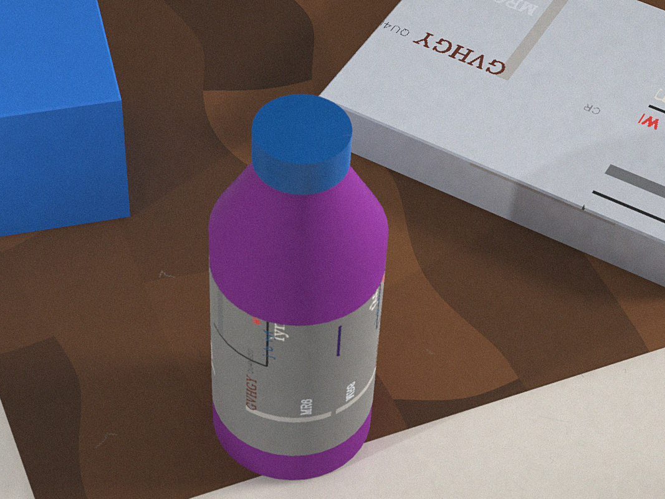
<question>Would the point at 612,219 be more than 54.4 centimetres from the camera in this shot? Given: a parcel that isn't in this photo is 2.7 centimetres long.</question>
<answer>yes</answer>
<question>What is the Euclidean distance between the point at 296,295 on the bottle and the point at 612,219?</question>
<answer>17.9 centimetres</answer>
